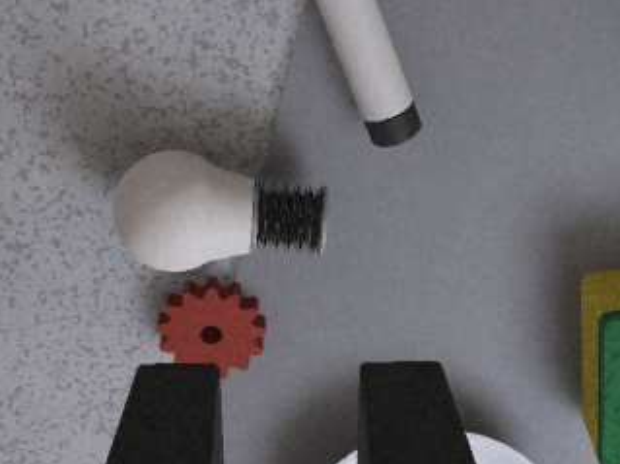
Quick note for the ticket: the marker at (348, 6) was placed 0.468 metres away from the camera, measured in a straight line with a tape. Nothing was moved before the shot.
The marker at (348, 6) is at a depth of 0.468 metres.
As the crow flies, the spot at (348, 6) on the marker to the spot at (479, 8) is 0.065 metres.
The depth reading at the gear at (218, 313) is 0.557 metres.
